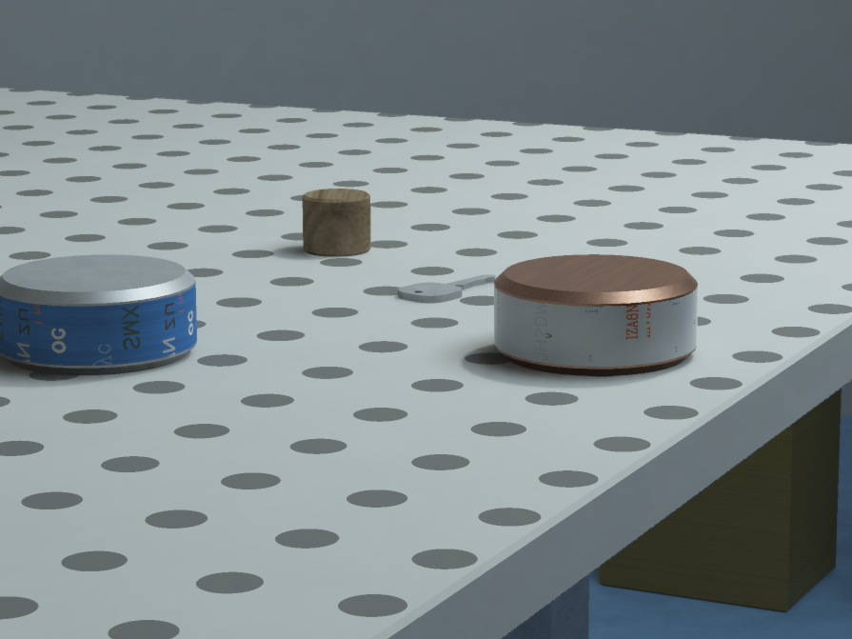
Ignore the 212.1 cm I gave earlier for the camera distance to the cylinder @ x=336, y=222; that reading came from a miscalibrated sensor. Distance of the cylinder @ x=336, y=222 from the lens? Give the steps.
Physical size ≈ 3.3 cm
Endpoints: (303, 222), (369, 222)
Size in the image = 369 − 303 = 66 px
Focal length ≈ 2640 px
Distance = focal length × physical size ÷ size in the image = 2640 × 3.3 ÷ 66 = 132.0 cm
